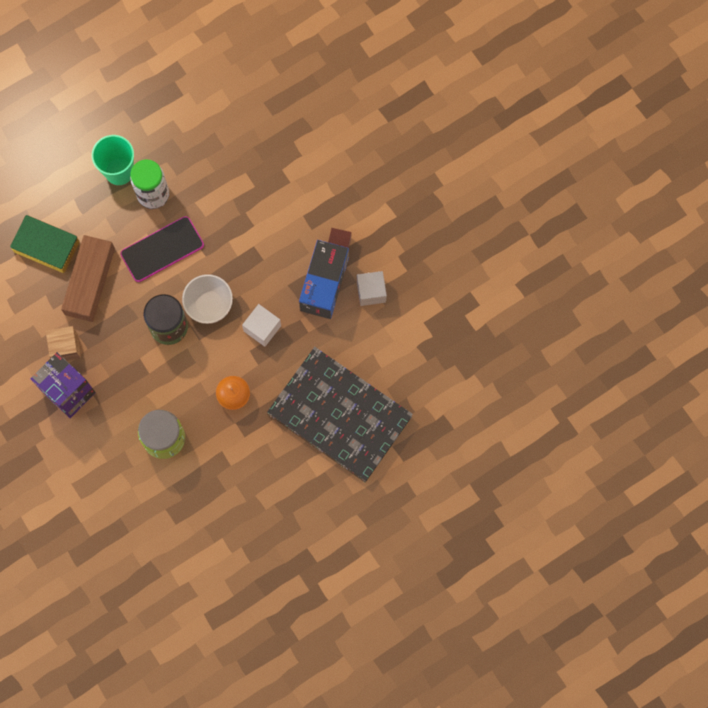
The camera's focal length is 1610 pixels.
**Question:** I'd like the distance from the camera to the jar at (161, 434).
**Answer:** 2.97 meters.

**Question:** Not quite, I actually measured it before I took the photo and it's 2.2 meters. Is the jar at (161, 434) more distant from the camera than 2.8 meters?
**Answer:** No.

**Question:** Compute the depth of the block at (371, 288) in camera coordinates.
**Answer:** 2.28 meters.

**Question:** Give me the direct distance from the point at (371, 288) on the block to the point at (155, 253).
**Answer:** 0.32 meters.

